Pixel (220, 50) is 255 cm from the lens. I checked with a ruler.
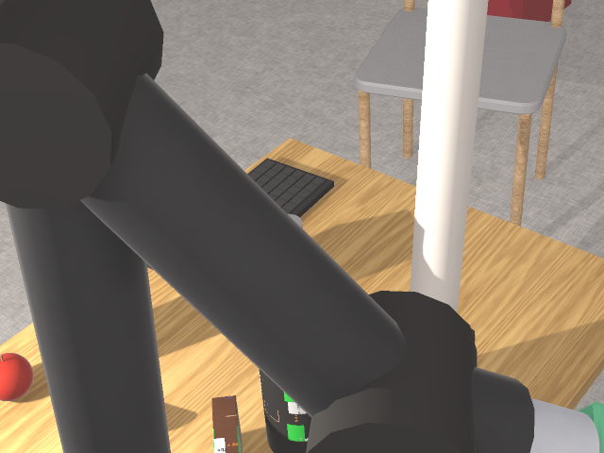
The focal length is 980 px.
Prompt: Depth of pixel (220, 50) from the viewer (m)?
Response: It's 2.55 m away.

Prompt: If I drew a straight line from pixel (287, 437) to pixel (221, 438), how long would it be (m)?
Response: 0.058 m

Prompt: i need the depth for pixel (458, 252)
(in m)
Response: 0.745 m.

